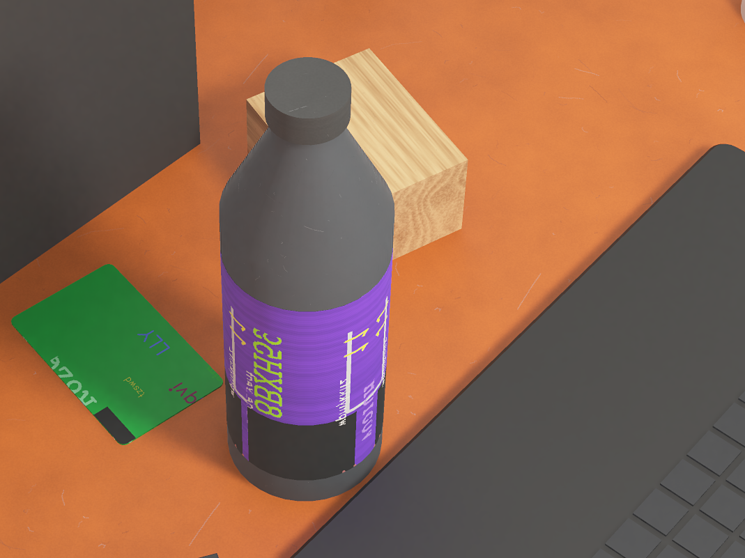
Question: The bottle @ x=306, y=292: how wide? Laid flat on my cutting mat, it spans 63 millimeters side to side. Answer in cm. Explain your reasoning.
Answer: Real span ≈ 6.3 cm (as stated)
There's nothing to calculate: the width is 6.3 cm.
